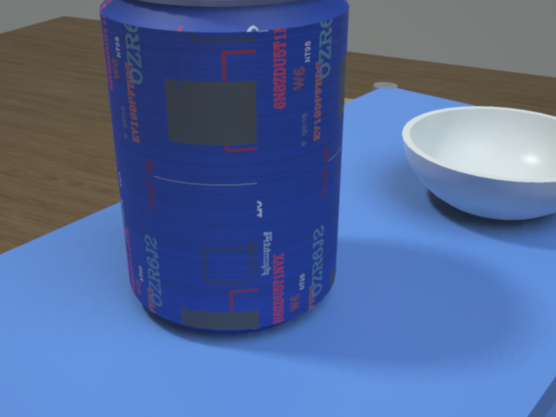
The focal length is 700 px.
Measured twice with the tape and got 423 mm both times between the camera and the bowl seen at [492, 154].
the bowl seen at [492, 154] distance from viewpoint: 423 mm
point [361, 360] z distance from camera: 271 mm
